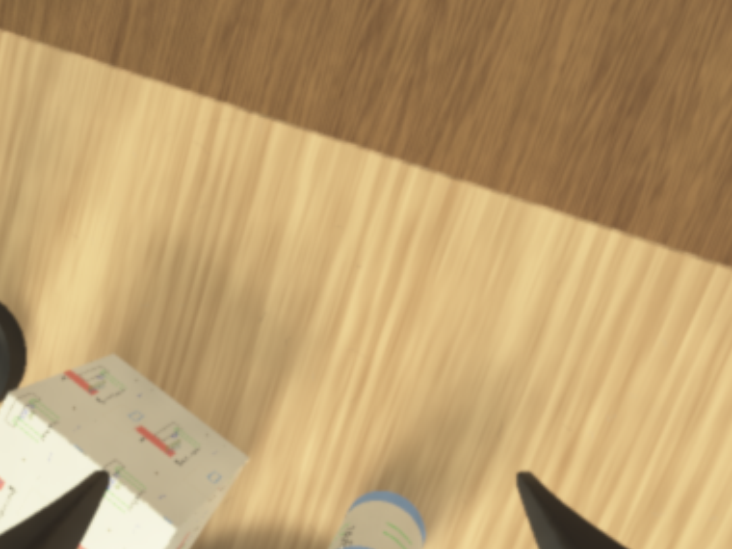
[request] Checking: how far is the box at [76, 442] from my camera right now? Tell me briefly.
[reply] 0.342 meters, roughly.
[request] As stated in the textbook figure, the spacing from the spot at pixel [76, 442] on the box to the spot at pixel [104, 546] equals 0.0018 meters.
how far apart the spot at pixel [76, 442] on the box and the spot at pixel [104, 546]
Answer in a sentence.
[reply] About 0.061 meters, going by the photo. Is 0.0018 meters a typo?
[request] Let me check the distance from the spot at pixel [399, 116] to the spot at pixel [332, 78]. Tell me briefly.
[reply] Around 0.155 meters.
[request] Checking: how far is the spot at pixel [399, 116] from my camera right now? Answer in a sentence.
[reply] I'd say 1.185 meters.
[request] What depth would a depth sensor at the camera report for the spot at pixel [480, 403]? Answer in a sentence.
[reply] The spot at pixel [480, 403] sits about 0.388 meters away.
